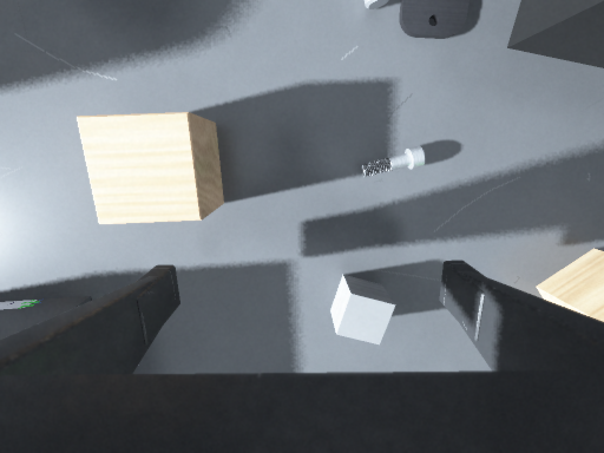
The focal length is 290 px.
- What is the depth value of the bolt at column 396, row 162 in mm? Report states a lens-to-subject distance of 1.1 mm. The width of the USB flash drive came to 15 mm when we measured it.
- I think there's been a mix-up: it looks like 127 mm, not 1.1 mm.
